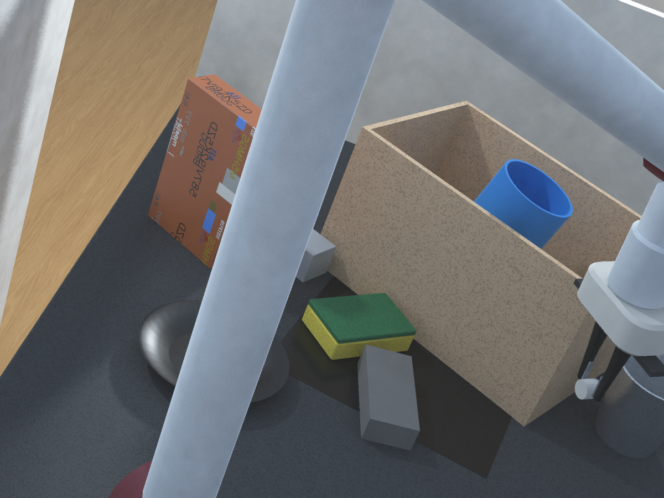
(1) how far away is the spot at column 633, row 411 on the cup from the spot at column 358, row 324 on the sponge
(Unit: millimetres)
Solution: Close to 283 mm.
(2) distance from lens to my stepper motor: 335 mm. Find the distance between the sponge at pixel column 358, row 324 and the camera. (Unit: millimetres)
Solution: 1170 mm or so.
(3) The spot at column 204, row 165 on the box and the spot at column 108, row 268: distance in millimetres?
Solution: About 141 mm.
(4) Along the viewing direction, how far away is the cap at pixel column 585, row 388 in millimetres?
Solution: I'd say 1035 mm.
